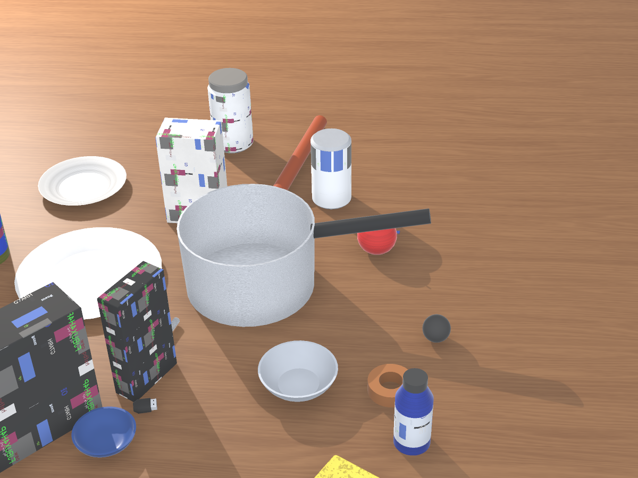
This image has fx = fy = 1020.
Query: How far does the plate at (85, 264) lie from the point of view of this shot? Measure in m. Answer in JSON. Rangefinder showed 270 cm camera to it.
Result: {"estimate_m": 2.7}
